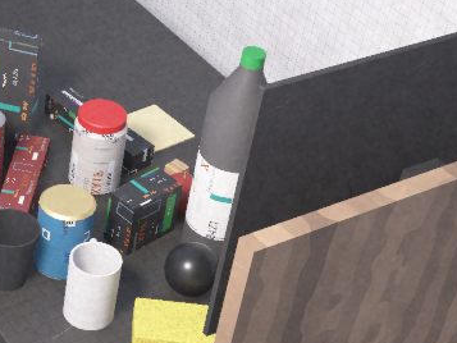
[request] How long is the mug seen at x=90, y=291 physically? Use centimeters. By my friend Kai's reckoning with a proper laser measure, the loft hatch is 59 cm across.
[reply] Approximately 11 cm
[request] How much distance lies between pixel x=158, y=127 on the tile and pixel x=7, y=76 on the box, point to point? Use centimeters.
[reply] Approximately 27 cm
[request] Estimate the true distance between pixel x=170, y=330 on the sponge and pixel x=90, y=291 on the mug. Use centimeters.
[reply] Approximately 11 cm
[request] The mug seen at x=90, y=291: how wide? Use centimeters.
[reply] Approximately 6 cm
